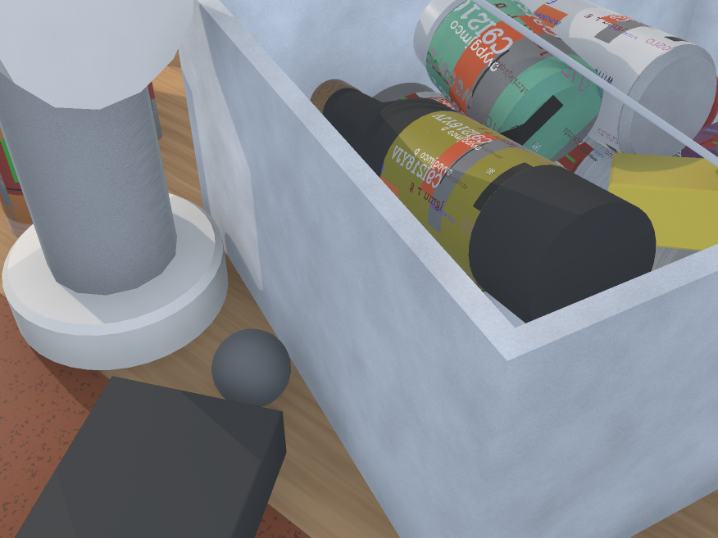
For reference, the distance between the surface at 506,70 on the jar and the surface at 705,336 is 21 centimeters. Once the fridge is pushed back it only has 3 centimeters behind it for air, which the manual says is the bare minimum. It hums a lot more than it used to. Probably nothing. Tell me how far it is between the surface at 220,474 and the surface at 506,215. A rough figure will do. Taking depth into account, the surface at 220,474 and the surface at 506,215 are 21 centimeters apart.
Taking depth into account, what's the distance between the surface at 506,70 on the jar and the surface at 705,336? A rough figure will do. Straight-line distance, the surface at 506,70 on the jar to the surface at 705,336: 21 centimeters.
